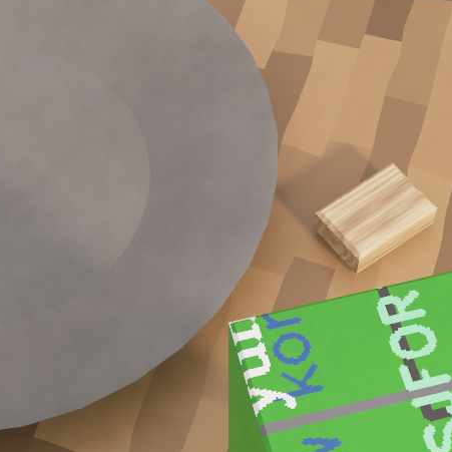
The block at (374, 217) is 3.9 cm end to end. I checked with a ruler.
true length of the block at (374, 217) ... 3.9 cm
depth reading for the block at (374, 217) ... 42.7 cm
